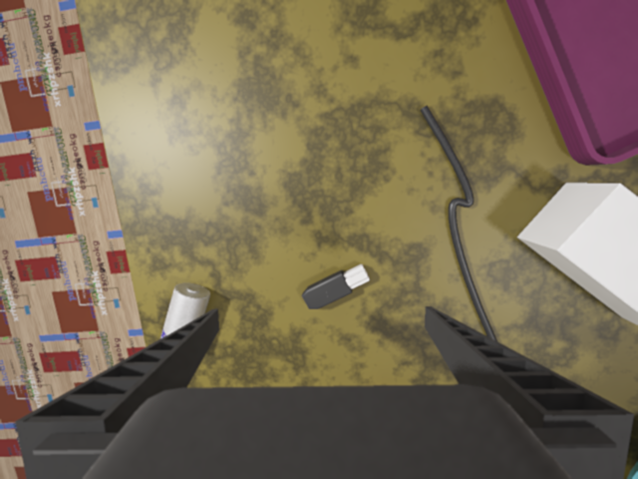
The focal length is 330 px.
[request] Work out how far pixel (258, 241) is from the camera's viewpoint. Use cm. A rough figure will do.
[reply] 25 centimetres
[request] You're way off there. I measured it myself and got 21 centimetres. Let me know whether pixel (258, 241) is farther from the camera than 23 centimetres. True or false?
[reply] false
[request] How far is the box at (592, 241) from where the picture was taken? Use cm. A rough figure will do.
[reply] 15 centimetres
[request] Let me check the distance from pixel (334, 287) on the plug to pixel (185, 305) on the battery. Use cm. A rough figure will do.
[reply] 9 centimetres
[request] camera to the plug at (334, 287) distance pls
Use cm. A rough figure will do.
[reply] 20 centimetres
